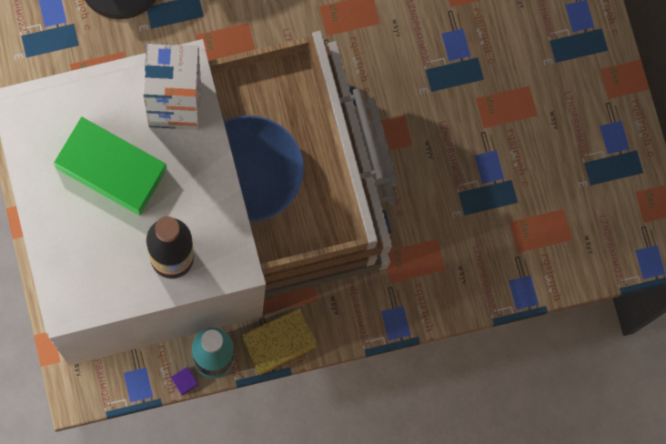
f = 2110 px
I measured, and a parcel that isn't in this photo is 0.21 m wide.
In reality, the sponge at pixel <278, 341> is 0.06 m wide.
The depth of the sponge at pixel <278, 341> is 3.14 m.
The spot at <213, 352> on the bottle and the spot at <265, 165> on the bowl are 0.27 m apart.
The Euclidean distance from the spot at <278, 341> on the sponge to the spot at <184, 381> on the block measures 0.15 m.
